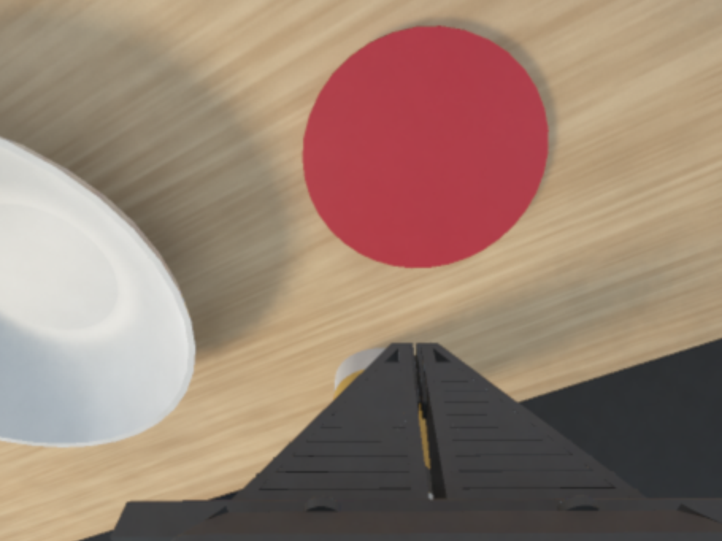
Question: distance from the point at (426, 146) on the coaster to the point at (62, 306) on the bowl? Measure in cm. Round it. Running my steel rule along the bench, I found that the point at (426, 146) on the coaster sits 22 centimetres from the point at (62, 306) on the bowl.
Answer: 22 centimetres.

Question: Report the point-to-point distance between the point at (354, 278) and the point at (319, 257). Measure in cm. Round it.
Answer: 2 centimetres.

